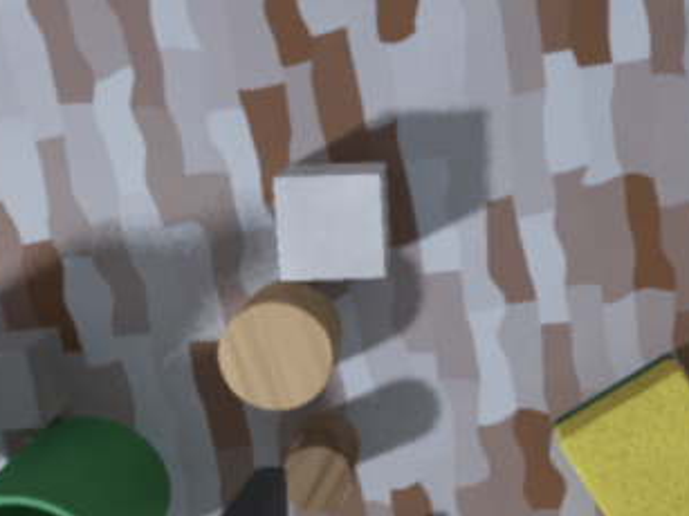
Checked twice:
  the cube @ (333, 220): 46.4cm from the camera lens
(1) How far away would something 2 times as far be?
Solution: That comes to 92.8cm.
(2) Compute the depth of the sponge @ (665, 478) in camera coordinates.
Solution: Depth: 49.9cm.
